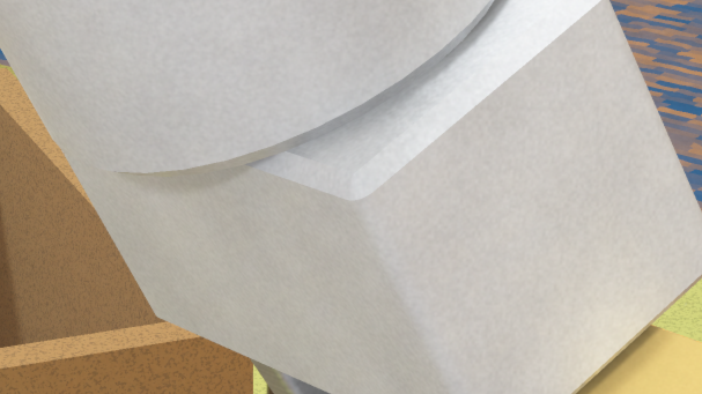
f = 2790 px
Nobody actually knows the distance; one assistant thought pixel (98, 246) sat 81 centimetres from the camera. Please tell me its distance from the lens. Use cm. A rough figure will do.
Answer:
93 centimetres
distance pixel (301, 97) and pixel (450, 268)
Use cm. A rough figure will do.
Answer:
3 centimetres
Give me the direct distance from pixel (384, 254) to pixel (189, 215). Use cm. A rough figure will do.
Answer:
5 centimetres
